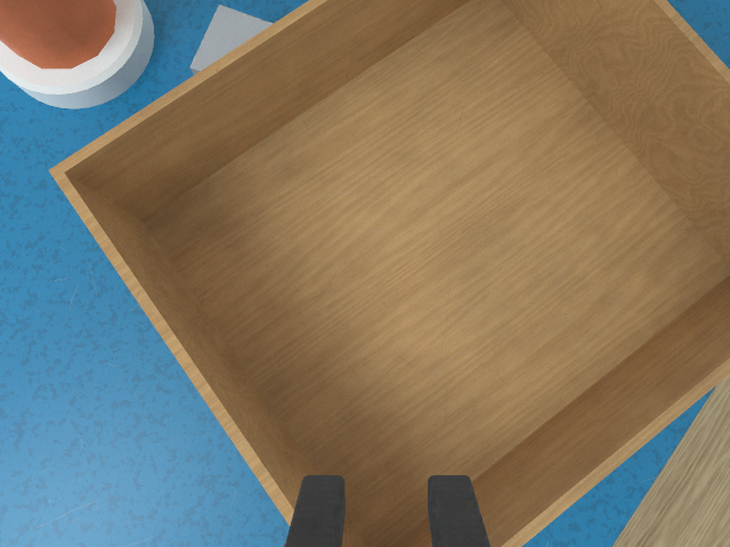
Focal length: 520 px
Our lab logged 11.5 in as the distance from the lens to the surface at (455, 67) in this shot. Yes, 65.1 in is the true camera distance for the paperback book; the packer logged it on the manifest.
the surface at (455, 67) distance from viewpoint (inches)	11.5
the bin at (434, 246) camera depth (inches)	10.9
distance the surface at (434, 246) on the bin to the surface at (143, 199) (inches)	5.9
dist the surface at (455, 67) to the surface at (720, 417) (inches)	33.9
